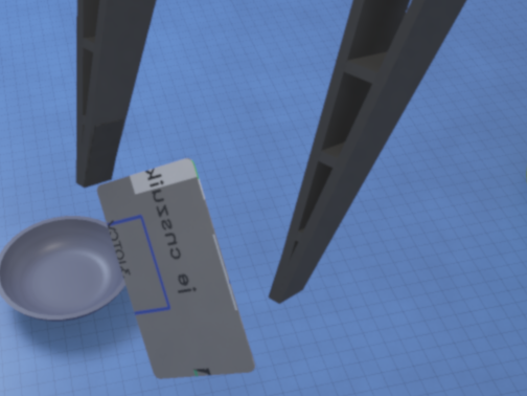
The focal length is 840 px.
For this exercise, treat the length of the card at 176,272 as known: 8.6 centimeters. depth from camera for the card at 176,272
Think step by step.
Real size ≈ 8.6 cm (your figure)
Edges: (144, 172), (206, 375)
Size in the image = √((206 - 144)² + (375 - 172)²) = 212 px
Distance from the camera = focal length × real size / size in the image = 840 × 8.6 / 212 = 34.1 cm
